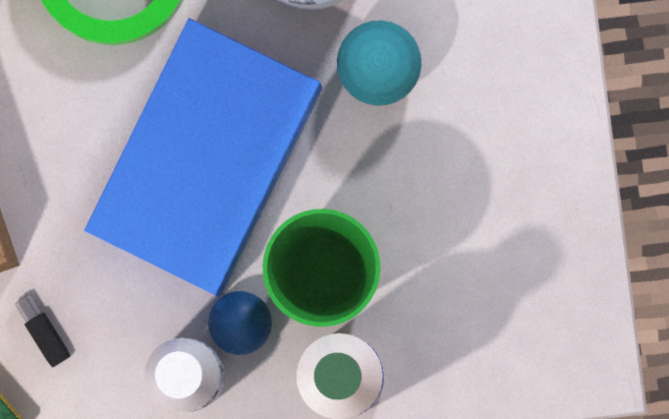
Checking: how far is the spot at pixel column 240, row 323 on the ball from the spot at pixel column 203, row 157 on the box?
About 0.4 feet
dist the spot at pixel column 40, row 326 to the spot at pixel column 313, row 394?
About 0.7 feet
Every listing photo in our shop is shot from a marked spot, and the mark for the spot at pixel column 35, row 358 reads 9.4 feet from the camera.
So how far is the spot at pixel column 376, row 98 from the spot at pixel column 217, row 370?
About 0.7 feet
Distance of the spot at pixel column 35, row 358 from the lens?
9.4 feet
